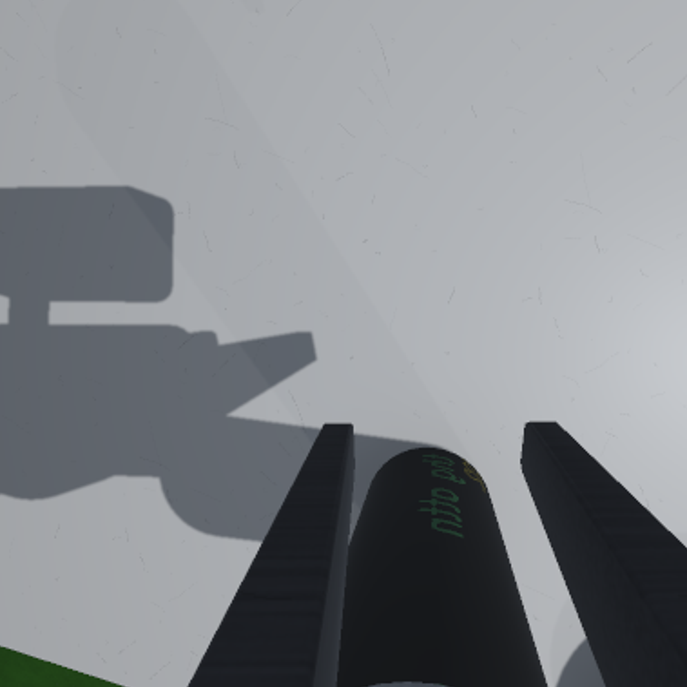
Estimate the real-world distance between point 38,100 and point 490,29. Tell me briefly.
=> The distance from point 38,100 to point 490,29 is 194 mm.
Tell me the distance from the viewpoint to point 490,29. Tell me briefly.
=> Along the camera's viewing axis, point 490,29 is 181 mm out.
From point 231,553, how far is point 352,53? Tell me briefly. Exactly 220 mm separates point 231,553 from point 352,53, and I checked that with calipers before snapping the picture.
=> The segment joining point 231,553 and point 352,53 has a length of 220 mm.
